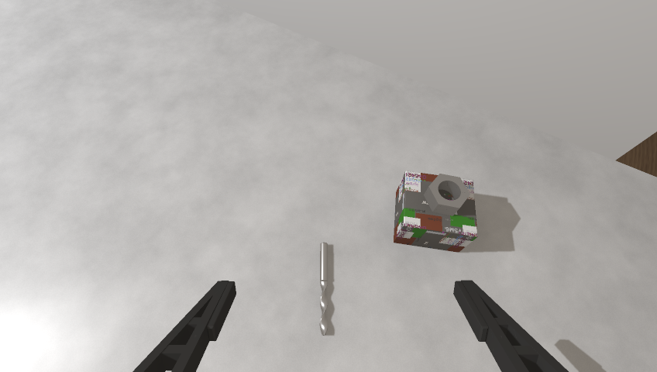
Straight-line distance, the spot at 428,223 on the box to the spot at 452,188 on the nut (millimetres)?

about 41 mm

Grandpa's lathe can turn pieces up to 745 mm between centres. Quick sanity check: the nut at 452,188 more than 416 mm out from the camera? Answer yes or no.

no

